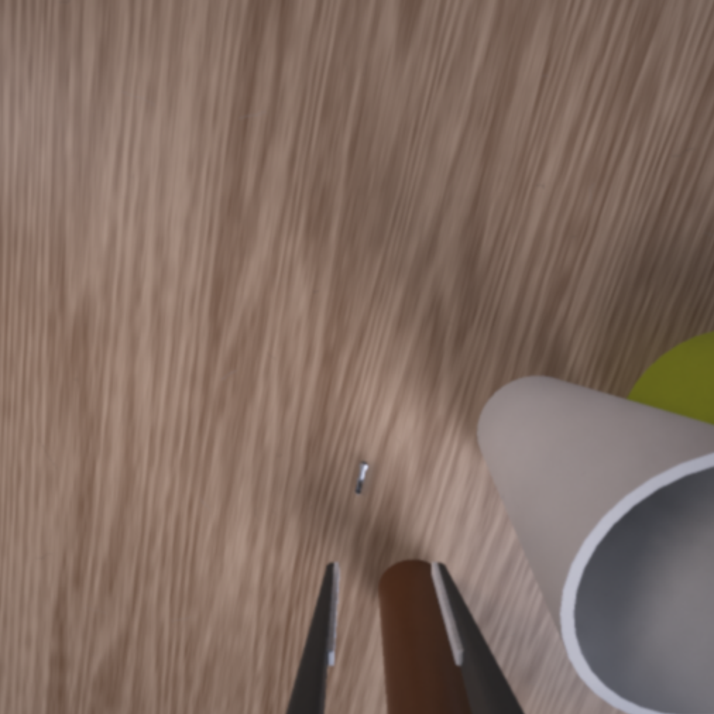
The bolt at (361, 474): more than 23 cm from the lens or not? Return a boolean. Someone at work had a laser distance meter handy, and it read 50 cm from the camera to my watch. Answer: false
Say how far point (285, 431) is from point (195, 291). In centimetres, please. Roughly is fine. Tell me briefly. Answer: About 7 cm apart.
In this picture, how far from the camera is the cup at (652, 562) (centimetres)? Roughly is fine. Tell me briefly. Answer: The cup at (652, 562) sits about 14 cm away.
